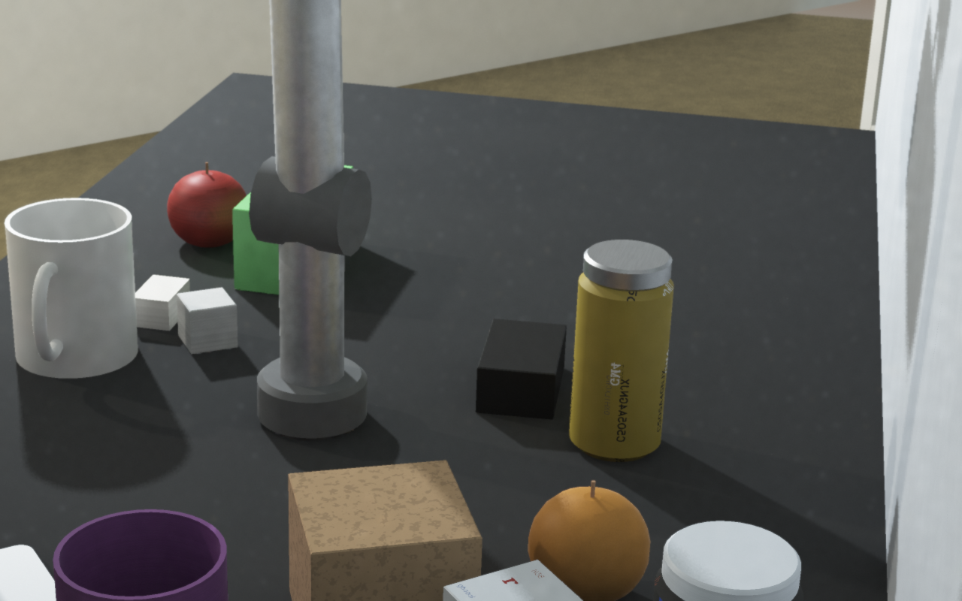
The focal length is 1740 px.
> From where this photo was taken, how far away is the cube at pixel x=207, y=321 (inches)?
51.4
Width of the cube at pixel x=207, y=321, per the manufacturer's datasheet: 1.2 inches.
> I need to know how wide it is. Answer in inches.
1.2
